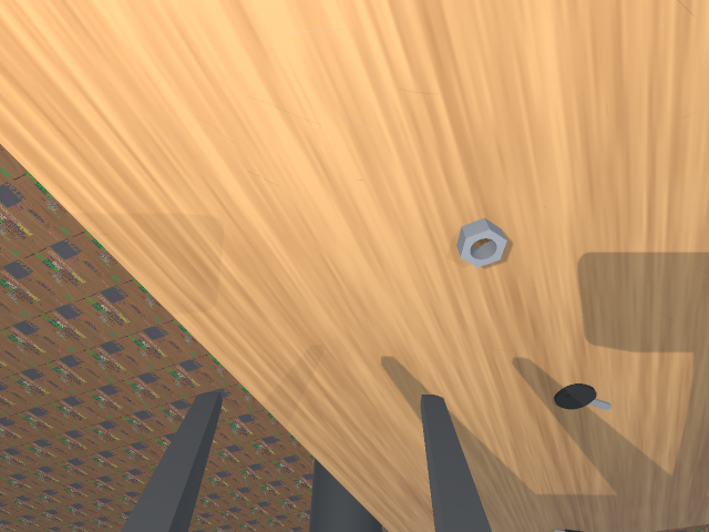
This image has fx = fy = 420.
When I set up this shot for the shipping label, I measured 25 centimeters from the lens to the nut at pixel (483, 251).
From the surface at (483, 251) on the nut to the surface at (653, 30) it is 13 centimeters.
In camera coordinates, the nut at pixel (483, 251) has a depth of 25 centimeters.
